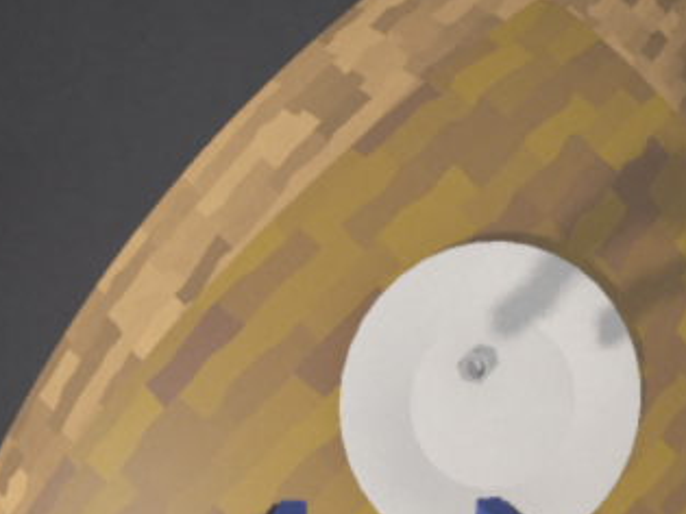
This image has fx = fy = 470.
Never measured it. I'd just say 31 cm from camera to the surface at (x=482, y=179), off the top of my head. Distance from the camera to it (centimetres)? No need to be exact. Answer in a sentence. I'd estimate 28 cm.
